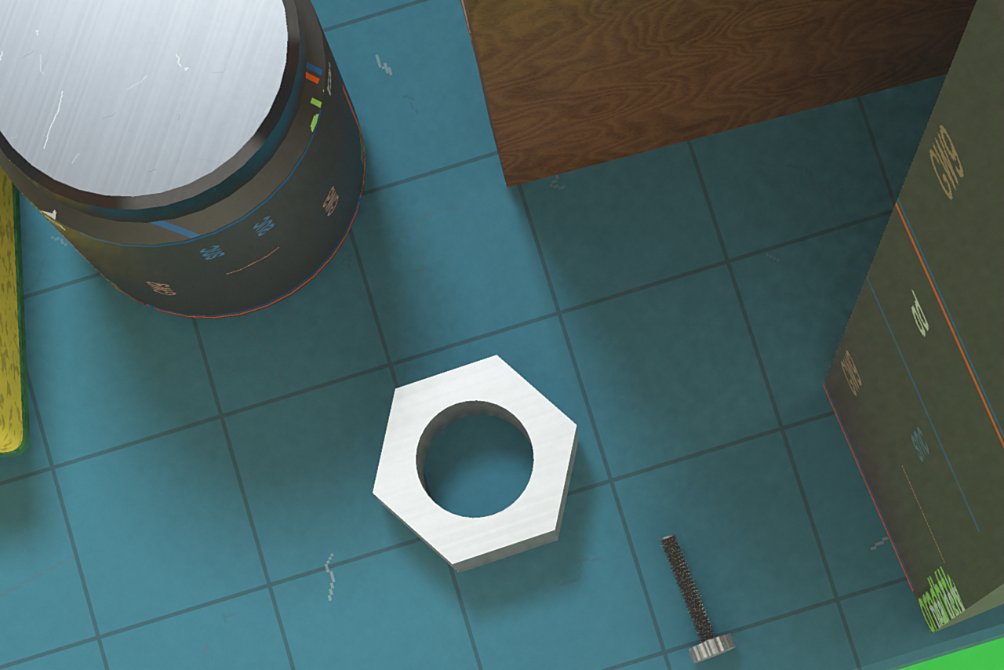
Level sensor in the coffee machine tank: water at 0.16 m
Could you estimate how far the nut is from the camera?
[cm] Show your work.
Physical span ~ 4.4 cm
Opposite edges: (376, 497), (576, 431)
Apparent span = sqrt((576 - 376)**2 + (497 - 431)**2) = 211 px
Focal length ~ 2760 px
Depth = focal length * physical span / apparent span = 2760 * 4.4 / 211 = 57.6 cm
